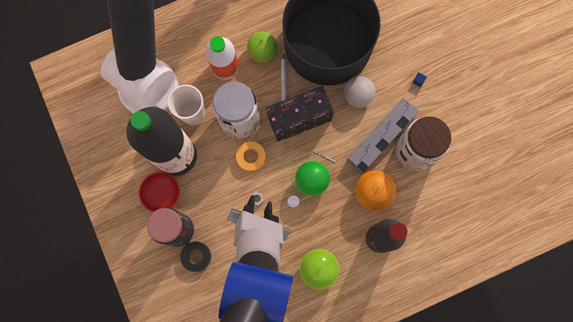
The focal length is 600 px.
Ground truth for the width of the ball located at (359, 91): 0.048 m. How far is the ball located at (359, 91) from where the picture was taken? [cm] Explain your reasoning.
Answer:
Real span ≈ 4.8 cm (your figure)
Endpoints: (344, 91), (375, 91)
Apparent span = 375 − 344 = 31 px
Distance from the camera = focal length × real span ÷ apparent span = 600 × 4.8 ÷ 31 = 92.9 cm
